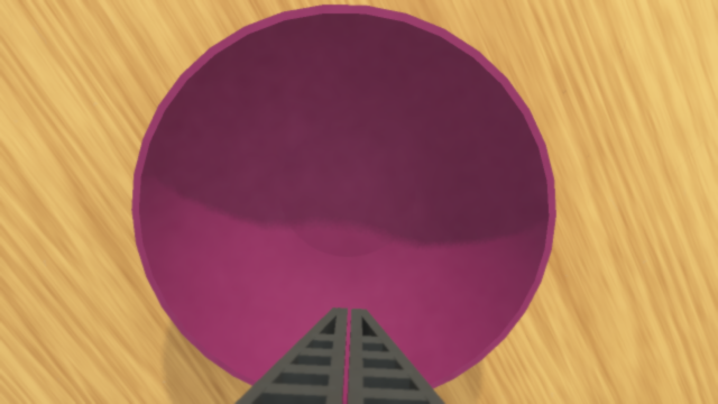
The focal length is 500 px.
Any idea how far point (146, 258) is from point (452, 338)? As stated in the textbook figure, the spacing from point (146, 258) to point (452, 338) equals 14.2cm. 14.2cm.
